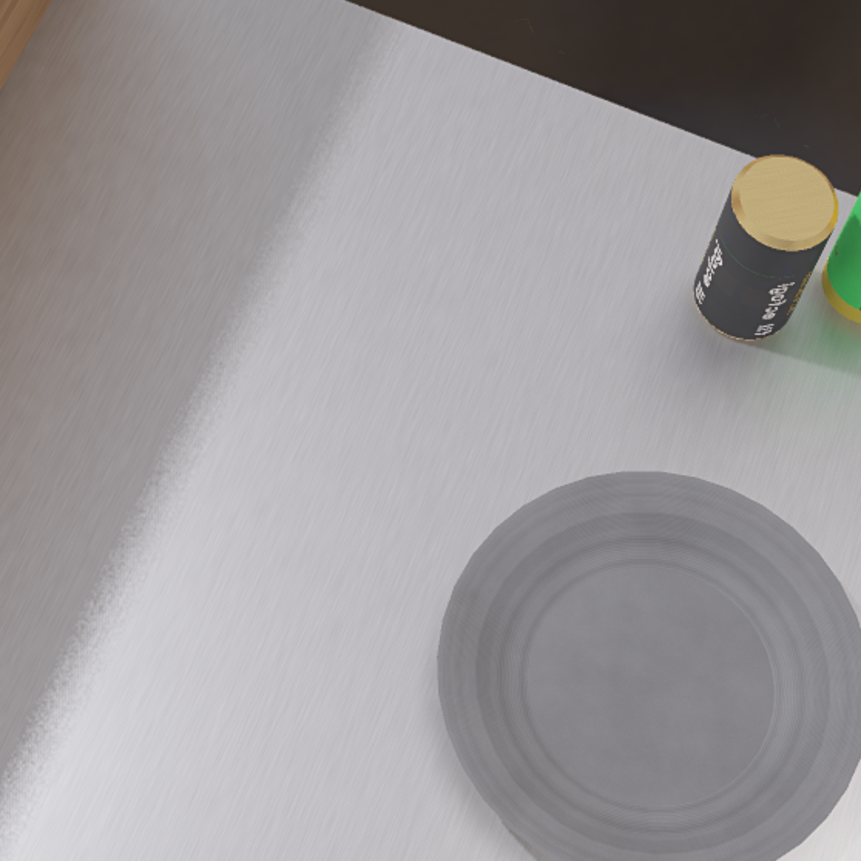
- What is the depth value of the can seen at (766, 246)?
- It's 1.3 m away.
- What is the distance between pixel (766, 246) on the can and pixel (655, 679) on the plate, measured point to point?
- ~0.26 m
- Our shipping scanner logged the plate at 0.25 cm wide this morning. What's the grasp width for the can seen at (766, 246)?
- About 0.06 m across.
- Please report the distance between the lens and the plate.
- That's 1.29 m.
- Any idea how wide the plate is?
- About 0.25 m, going by the photo. Is 0.25 cm a typo?
